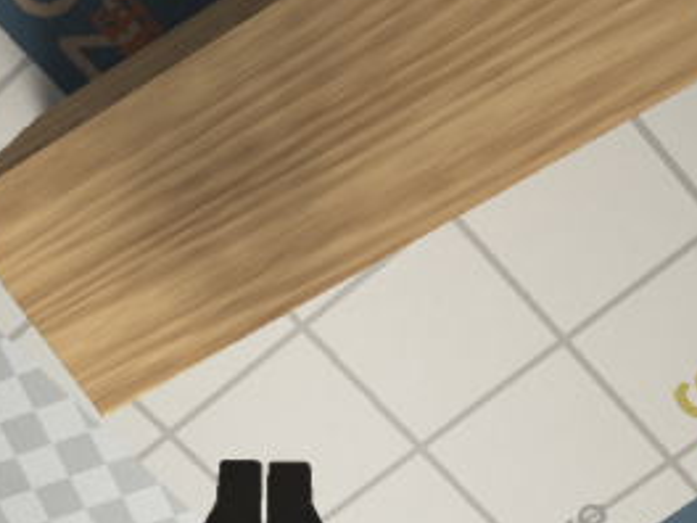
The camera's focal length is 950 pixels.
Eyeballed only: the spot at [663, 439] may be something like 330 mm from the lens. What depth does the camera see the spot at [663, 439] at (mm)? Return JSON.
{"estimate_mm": 280}

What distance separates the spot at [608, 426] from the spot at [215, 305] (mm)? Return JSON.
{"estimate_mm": 146}

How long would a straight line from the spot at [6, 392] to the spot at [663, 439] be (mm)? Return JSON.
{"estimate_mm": 184}

